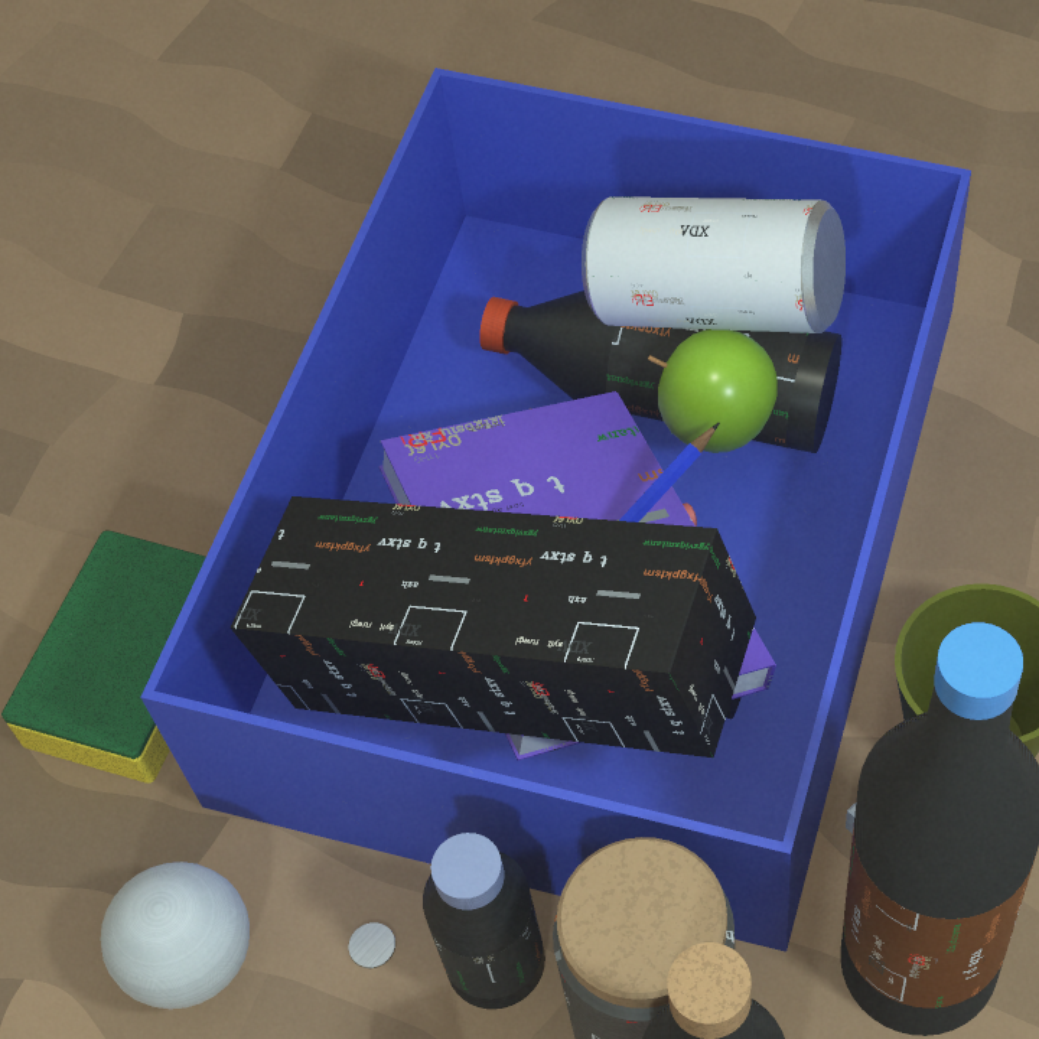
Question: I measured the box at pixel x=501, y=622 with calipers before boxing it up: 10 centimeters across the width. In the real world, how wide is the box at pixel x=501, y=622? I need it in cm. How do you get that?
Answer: Actual span = 10.0 cm (as stated)
No estimate is needed, so the answer is 10.0 cm.
